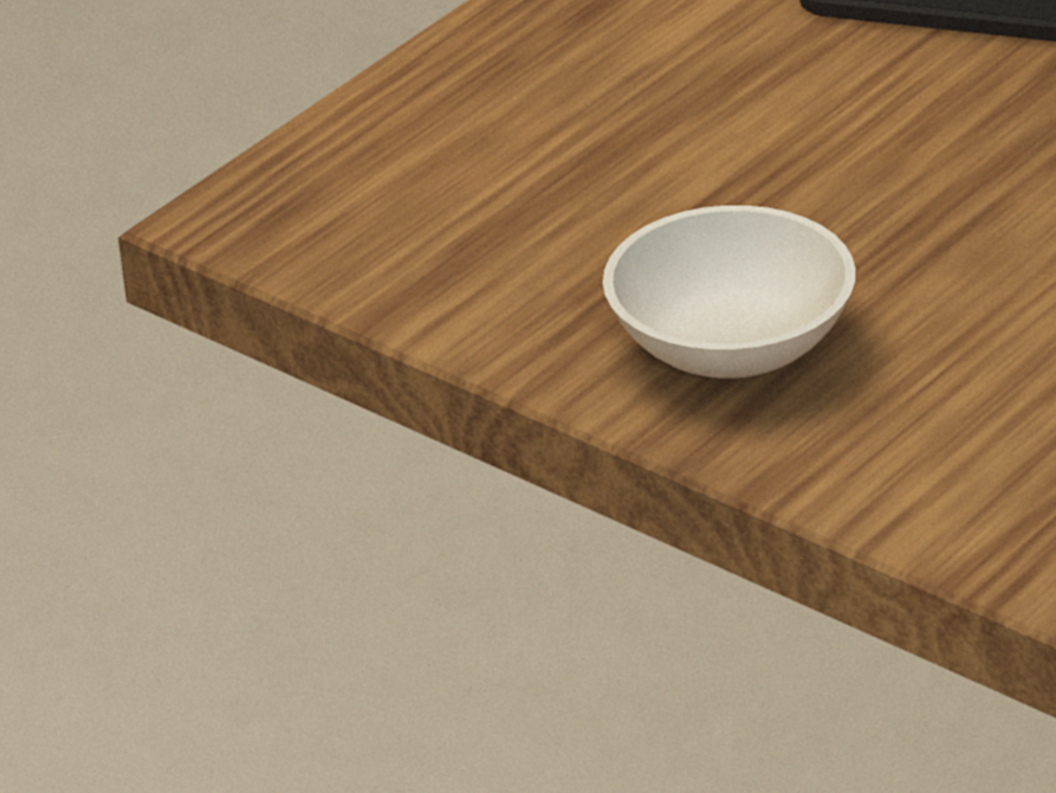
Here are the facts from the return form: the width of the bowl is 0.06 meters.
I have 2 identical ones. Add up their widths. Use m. 0.12 meters.
